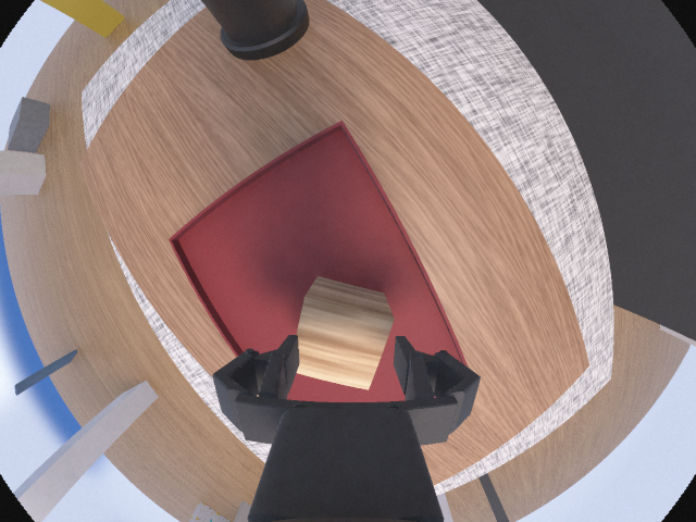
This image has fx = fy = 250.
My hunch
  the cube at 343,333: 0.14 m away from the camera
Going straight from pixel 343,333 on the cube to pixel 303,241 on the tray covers 0.084 m.
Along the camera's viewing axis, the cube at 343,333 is 0.154 m out.
